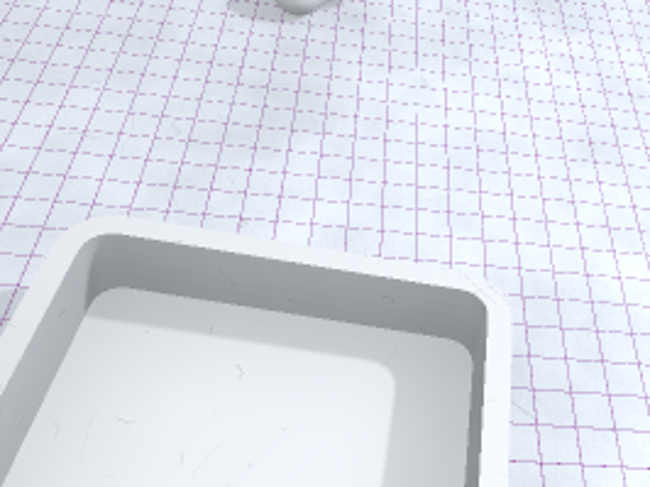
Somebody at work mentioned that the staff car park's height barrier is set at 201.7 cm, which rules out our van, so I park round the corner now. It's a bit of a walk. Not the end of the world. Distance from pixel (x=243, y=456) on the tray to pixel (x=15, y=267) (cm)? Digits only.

10

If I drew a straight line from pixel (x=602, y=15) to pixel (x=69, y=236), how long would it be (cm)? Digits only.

28.8

